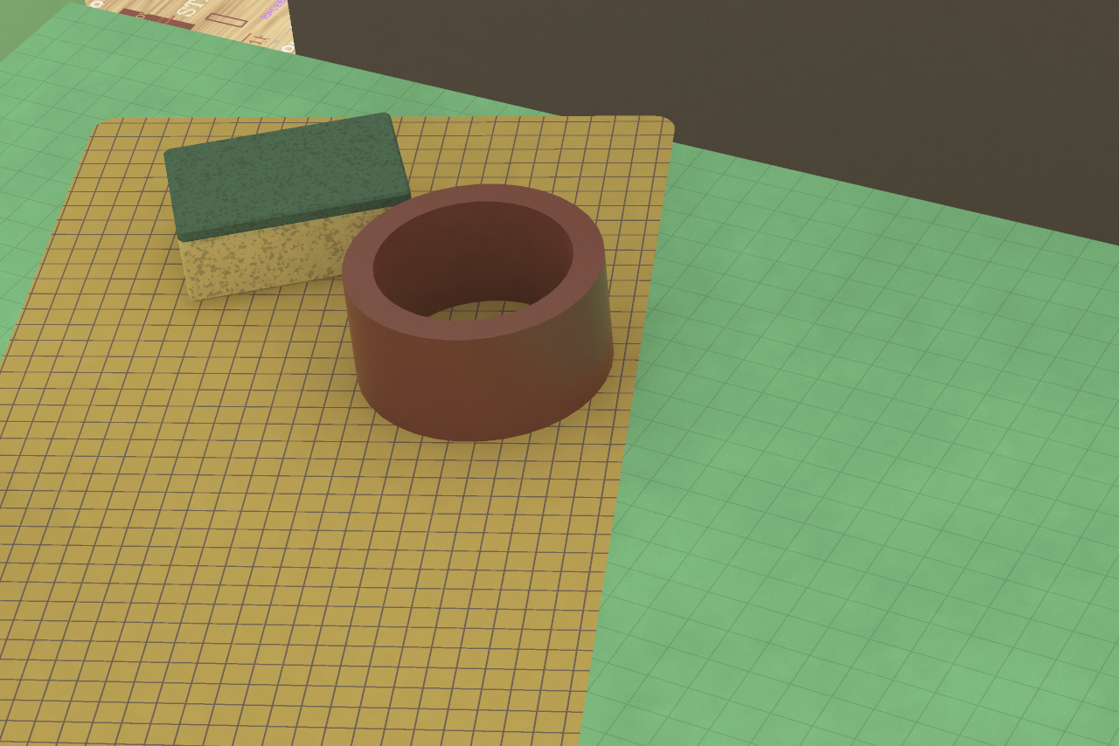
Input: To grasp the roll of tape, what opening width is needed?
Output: 10 cm
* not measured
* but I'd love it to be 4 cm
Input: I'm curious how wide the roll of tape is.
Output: 10 cm
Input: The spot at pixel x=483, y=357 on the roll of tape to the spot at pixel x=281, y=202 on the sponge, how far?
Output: 14 cm
